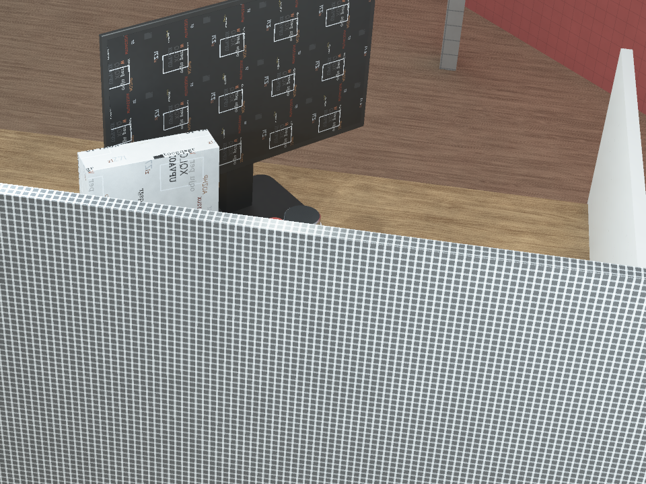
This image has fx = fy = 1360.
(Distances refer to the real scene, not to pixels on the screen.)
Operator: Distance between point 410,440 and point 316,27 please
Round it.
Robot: Straight line: 0.9 metres.
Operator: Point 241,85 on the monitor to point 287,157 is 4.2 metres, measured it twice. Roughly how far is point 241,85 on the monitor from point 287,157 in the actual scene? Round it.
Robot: According to the information above, 4.2 metres.
